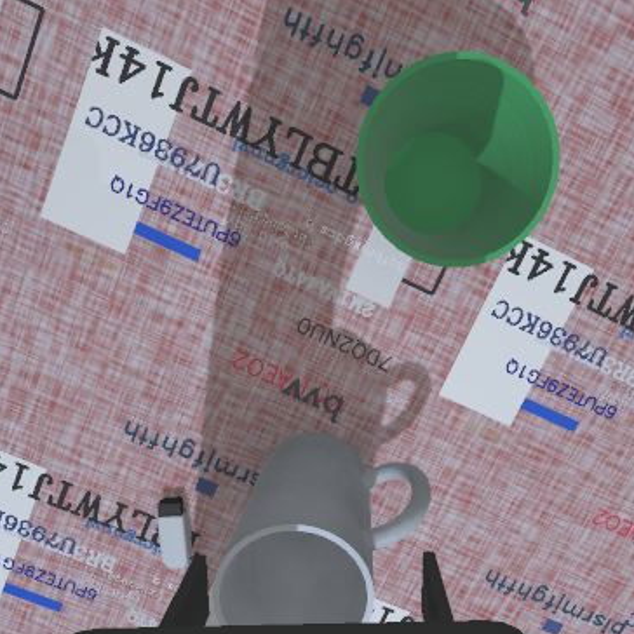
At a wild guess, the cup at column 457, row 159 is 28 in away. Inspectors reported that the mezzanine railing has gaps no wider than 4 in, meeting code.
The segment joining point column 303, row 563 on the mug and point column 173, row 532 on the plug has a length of 3 in.
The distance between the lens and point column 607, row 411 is 13 in.
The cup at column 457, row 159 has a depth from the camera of 12 in.
